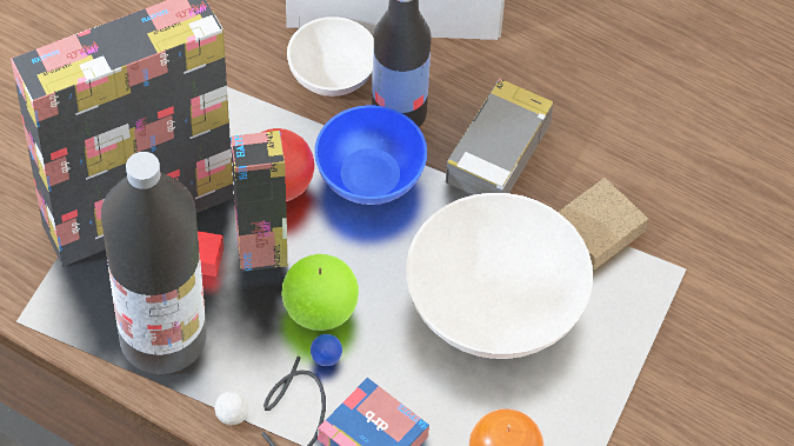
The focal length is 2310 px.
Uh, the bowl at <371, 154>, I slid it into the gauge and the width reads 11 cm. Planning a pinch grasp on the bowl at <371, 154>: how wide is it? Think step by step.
True size = 11.0 cm, as given
Answer: 11.0 cm
